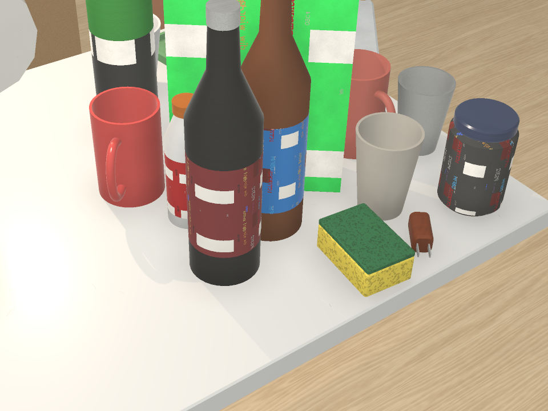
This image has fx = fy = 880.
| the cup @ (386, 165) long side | 10.9 centimetres |
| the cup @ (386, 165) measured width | 6.5 centimetres |
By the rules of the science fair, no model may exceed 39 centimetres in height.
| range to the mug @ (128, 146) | 96.2 centimetres |
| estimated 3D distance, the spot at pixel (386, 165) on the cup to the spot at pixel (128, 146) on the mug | 28.2 centimetres |
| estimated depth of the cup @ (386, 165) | 95.1 centimetres |
